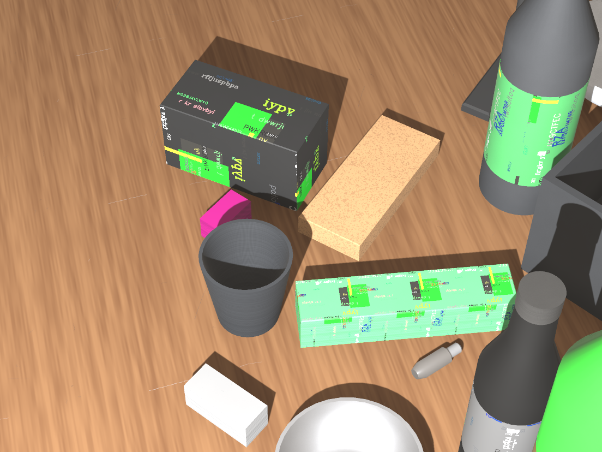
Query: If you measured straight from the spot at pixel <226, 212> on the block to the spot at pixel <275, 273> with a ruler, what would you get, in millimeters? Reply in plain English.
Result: A straight line from the spot at pixel <226, 212> on the block to the spot at pixel <275, 273> would be 88mm long.
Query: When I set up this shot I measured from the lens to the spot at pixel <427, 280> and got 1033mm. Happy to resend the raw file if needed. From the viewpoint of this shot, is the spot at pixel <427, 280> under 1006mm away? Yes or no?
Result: no
